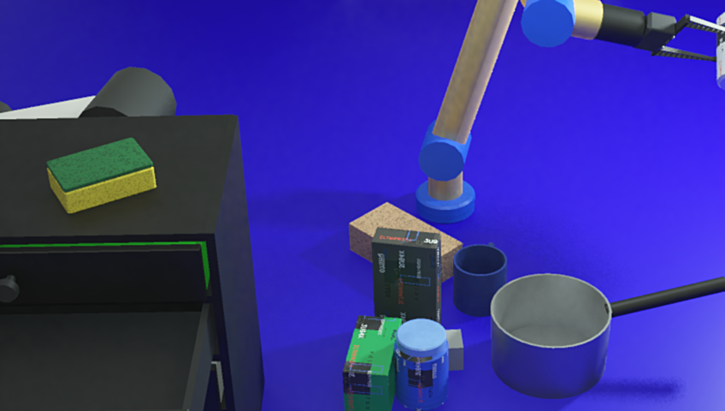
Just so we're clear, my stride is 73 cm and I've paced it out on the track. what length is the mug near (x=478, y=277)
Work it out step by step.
Depth ≈ 204.8 cm
Edge pixels: (480, 244), (480, 316)
Apparent size = 316 - 244 = 72 px
Focal length ≈ 1340 px
Physical size = depth × apparent size / focal length = 204.8 × 72 / 1340 = 11.0 cm
